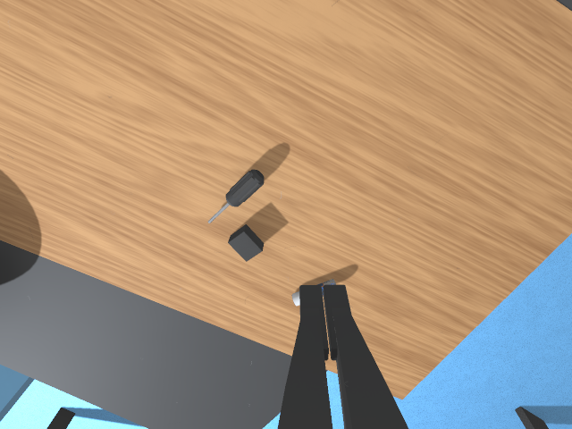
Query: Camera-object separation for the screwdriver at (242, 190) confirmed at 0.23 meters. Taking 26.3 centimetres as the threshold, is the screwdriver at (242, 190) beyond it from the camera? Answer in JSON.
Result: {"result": false}
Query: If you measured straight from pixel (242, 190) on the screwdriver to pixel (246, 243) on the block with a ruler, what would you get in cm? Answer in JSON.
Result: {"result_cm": 4.2}
